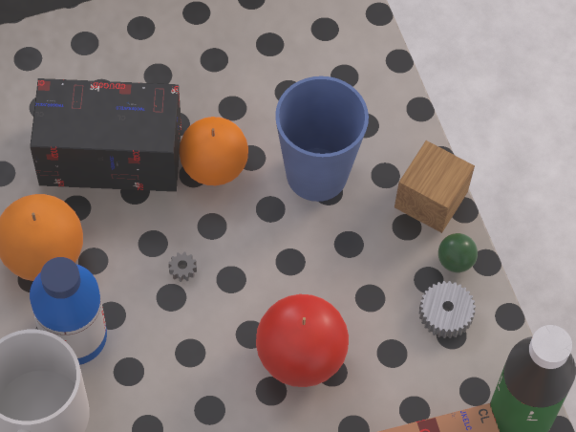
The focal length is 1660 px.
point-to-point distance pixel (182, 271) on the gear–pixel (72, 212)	0.11 meters
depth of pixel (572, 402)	2.26 meters
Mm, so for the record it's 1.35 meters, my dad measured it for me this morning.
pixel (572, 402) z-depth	1.35 meters
